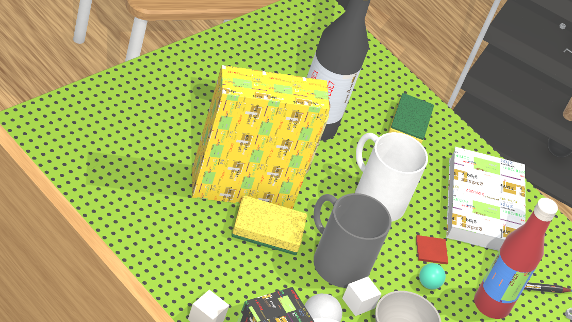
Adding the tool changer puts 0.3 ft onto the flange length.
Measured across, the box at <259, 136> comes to 0.5 ft.
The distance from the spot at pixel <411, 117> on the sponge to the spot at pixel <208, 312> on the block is 1.9 ft.
